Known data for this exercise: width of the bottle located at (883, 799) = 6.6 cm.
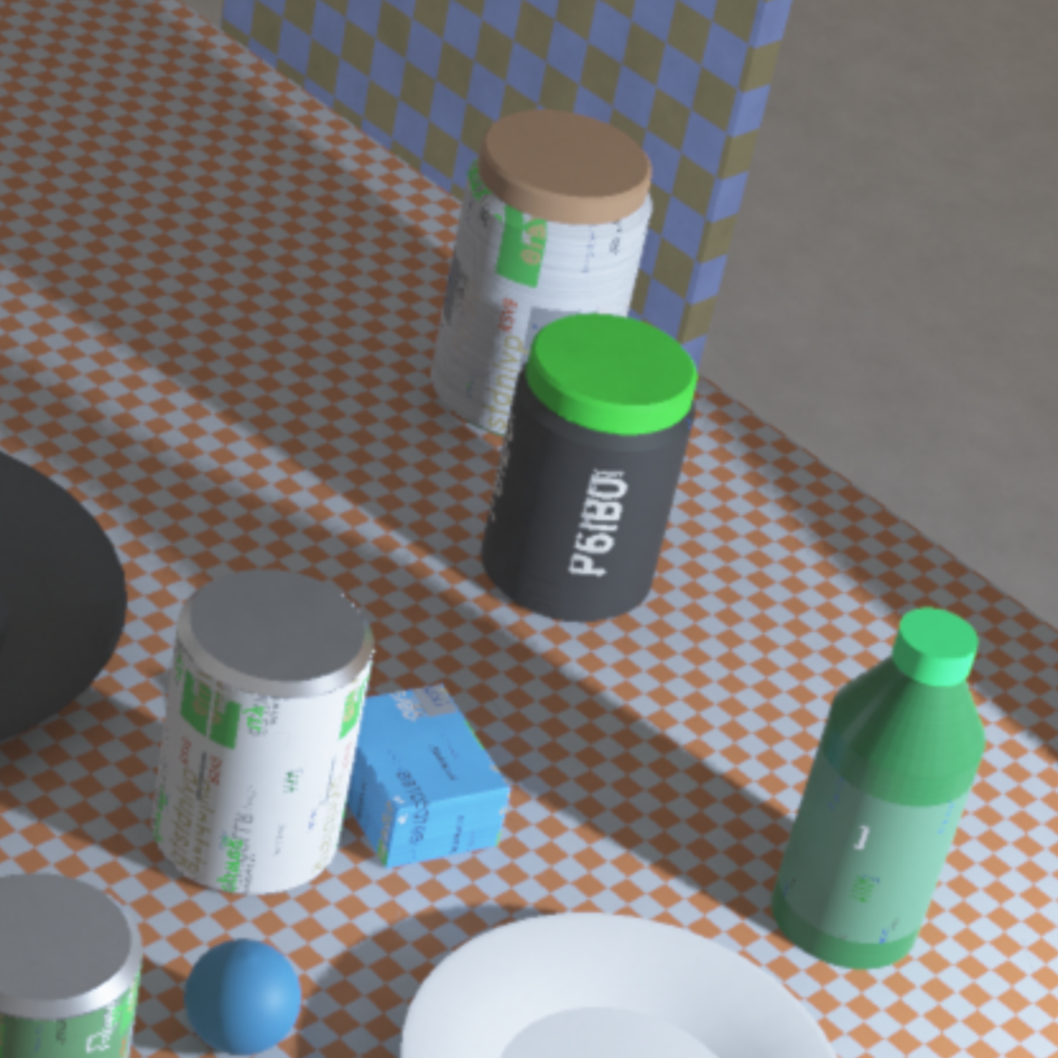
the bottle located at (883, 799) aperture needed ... 6.6 cm.
